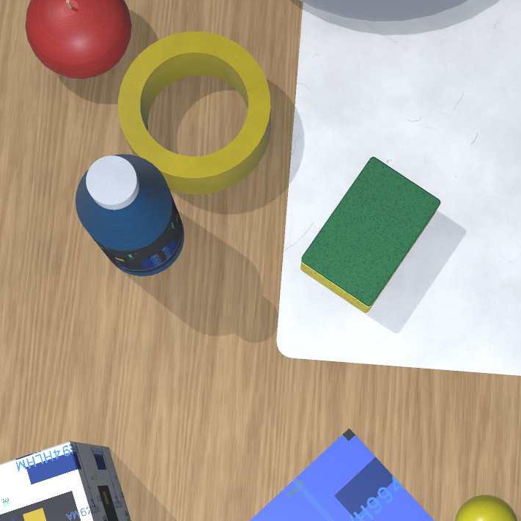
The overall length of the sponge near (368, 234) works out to 3.7 inches.
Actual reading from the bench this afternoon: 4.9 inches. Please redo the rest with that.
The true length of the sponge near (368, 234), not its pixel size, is 4.9 inches.
